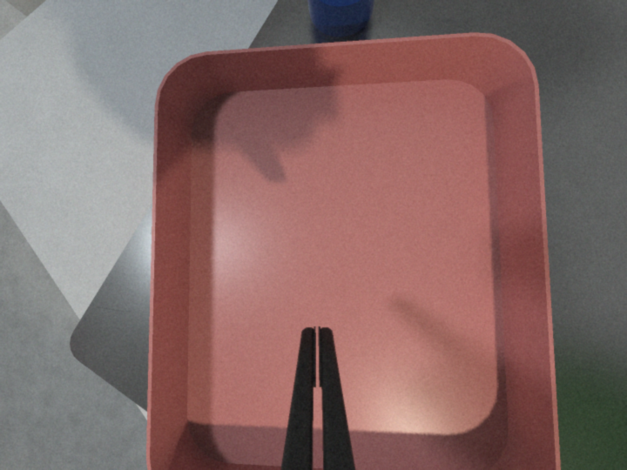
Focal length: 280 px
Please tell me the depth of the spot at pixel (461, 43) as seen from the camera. Around 16.1 cm.
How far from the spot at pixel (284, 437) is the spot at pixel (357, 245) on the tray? Roughly 14.1 cm in a straight line.
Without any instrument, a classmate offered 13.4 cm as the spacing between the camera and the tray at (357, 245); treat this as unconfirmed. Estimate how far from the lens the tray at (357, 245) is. 19.4 cm from the camera.
